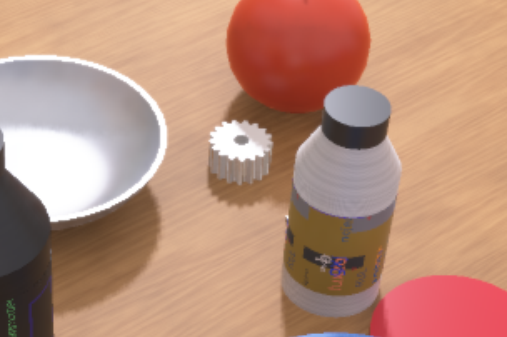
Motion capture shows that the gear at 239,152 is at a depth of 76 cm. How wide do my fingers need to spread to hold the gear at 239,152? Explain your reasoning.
Depth = 76.0 cm (given)
Opposite edges: (208, 148), (271, 155)
Size in the image = sqrt((271 - 208)**2 + (155 - 148)**2) = 63 px
Focal length ~ 1460 px
Real size = depth * size in the image / focal length = 76.0 * 63 / 1460 = 3.3 cm
